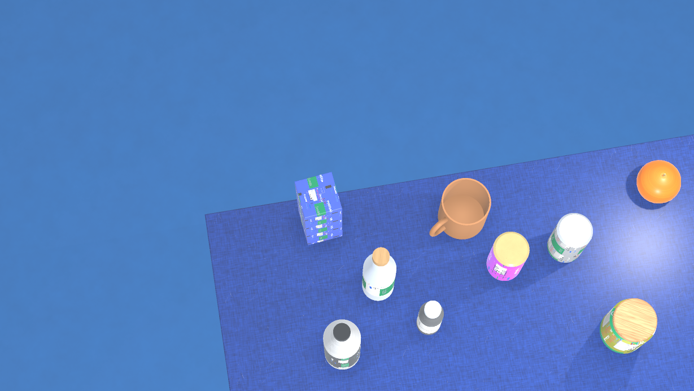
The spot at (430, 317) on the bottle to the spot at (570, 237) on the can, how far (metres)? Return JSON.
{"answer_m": 0.3}
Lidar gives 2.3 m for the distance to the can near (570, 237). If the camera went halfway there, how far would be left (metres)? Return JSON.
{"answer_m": 1.15}
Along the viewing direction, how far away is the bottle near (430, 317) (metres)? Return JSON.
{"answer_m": 2.26}
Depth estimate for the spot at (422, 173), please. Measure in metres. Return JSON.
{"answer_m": 3.43}
